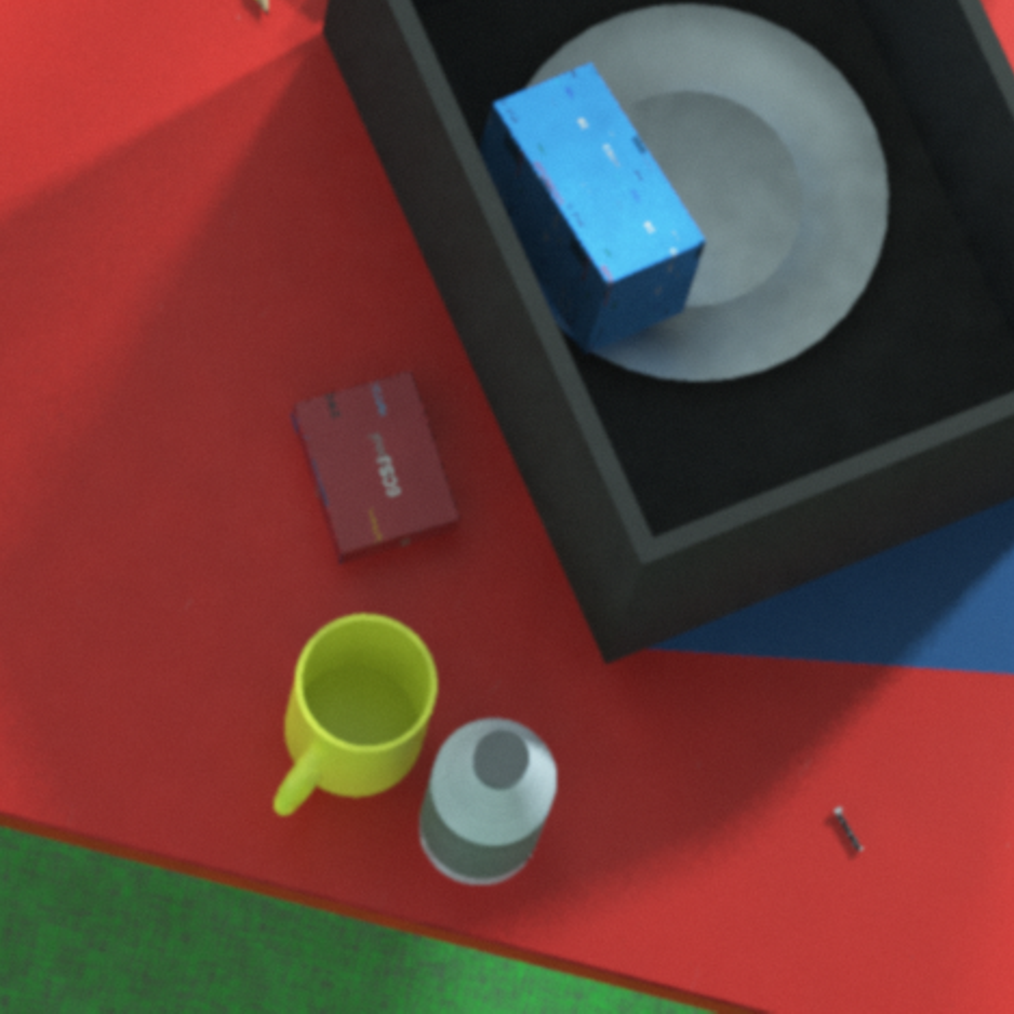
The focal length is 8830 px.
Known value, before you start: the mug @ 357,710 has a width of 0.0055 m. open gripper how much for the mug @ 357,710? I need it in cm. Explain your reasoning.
0.0055 m can't be right, so I'll go by the picture.
Depth ~ 488.1 cm
Opposite edges: (290, 706), (421, 735)
Apparent span = sqrt((421 - 290)**2 + (735 - 706)**2) = 134 px
Real span = depth * apparent span / focal length = 488.1 * 134 / 8830 = 7.4 cm
